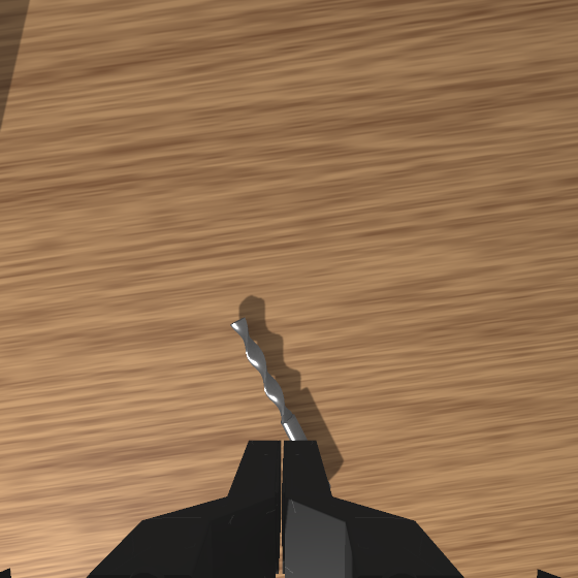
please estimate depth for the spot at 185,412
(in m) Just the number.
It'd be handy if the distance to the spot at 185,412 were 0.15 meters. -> 0.185
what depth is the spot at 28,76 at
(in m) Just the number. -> 0.159
